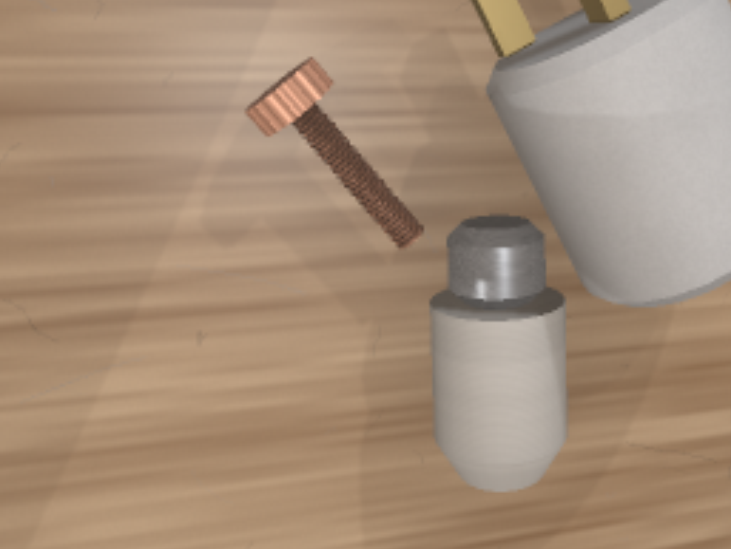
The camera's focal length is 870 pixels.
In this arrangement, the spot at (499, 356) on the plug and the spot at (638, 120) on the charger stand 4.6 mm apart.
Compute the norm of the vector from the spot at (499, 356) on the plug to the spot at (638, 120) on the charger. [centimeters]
4.6 mm can't be right. It looks like about 4.6 centimetres.
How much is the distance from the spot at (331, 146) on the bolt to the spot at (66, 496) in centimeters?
It's about 7.5 centimetres.
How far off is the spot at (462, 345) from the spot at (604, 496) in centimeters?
I get 5.9 centimetres.
